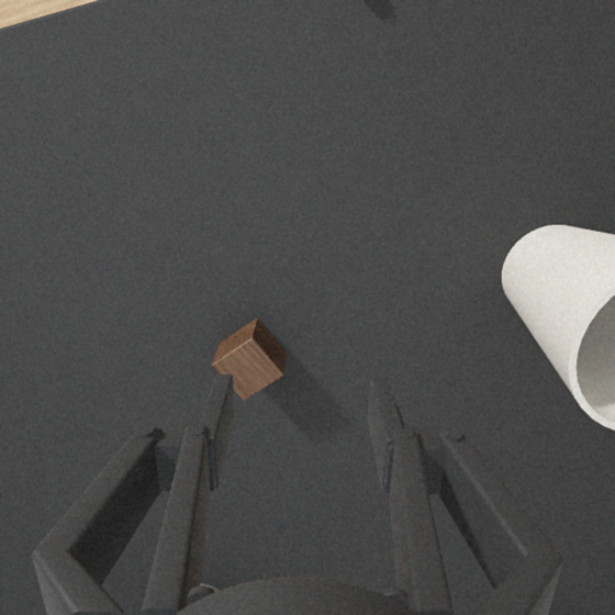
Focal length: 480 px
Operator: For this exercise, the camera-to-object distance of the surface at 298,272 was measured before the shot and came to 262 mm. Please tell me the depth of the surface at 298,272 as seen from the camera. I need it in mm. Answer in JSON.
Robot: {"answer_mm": 262}
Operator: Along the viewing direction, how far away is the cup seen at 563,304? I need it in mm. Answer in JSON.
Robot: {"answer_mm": 184}
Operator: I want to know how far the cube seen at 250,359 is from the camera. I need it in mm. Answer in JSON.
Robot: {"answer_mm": 251}
